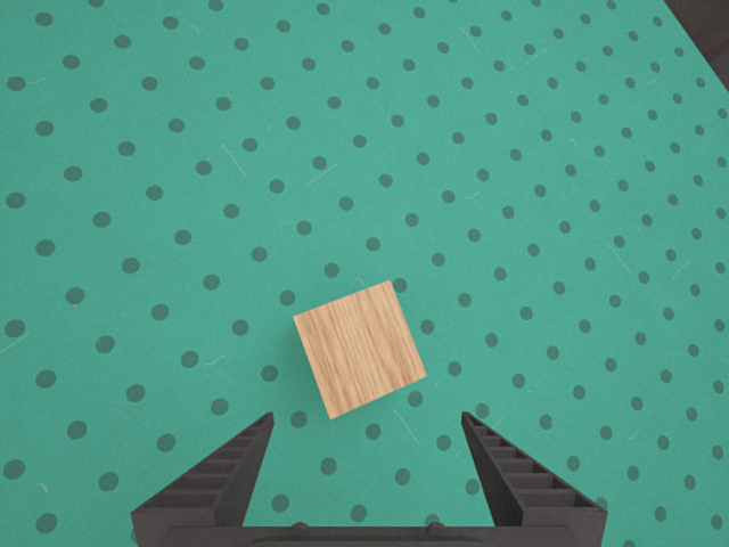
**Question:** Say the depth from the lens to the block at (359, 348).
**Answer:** I'd say 160 millimetres.

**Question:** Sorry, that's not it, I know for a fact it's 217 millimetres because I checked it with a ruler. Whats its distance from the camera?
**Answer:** No need to estimate: it's 217 millimetres.

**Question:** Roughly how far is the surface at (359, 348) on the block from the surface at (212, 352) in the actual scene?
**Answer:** Straight line: 138 millimetres.

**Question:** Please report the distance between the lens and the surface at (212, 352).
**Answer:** It's 269 millimetres away.

